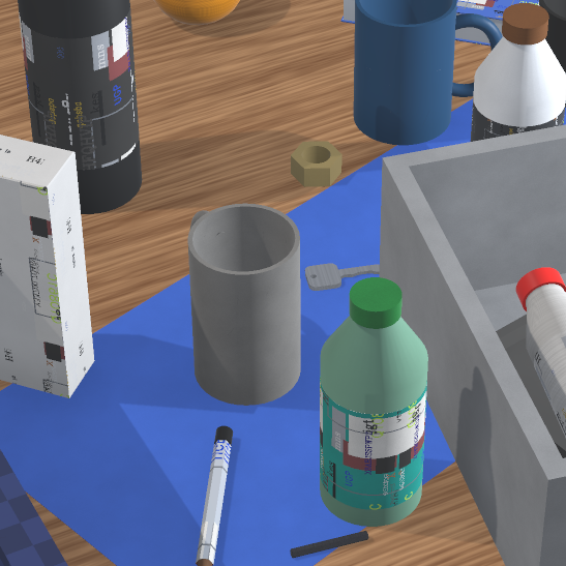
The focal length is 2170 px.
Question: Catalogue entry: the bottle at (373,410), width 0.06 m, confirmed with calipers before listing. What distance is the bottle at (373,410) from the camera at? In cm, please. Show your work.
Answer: Actual span = 6.0 cm (from the question)
Edges: (320, 401), (425, 401)
Apparent span = 425 - 320 = 105 px
Distance from the camera = focal length * actual span / apparent span = 2170 * 6.0 / 105 = 124.0 cm
